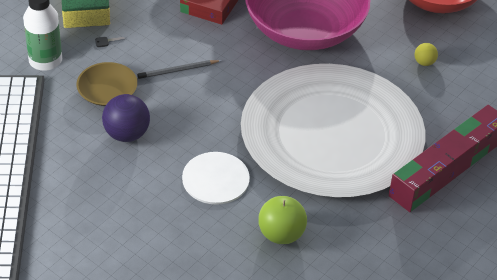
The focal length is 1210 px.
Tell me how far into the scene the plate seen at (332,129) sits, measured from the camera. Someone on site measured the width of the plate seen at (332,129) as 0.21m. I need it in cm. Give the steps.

Physical size = 21.0 cm (your figure)
Edges: (241, 120), (424, 139)
Size in the image = sqrt((424 - 241)^2 + (139 - 120)^2) = 184 px
Distance from the camera = focal length * physical size / size in the image = 1210 * 21.0 / 184 = 138.1 cm
